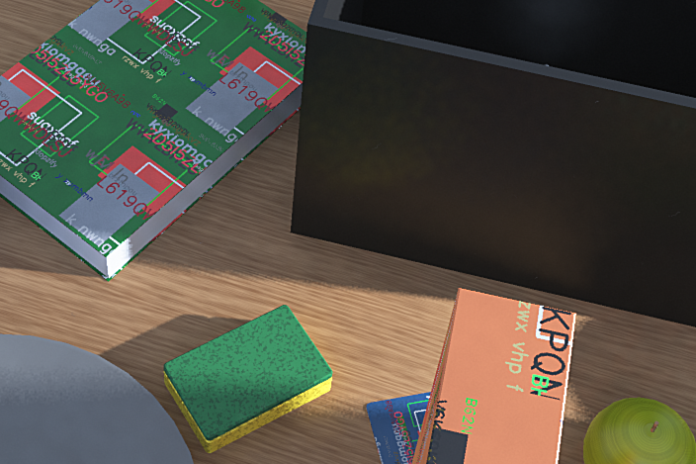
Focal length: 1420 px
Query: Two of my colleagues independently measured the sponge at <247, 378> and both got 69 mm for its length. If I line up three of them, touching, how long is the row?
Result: 207 mm.
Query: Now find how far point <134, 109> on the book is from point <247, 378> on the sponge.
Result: ~165 mm.
